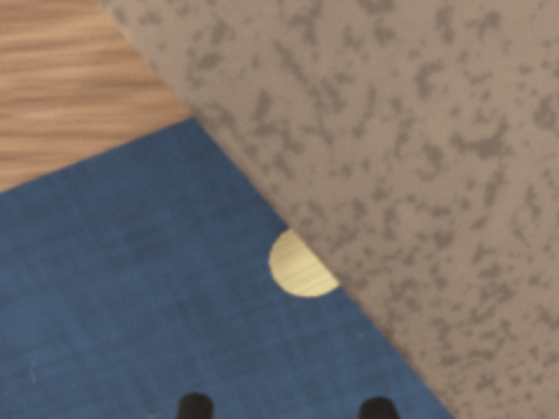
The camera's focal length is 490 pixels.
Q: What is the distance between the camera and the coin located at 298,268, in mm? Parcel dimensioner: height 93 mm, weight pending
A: ~132 mm
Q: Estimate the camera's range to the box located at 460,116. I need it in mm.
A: ~50 mm
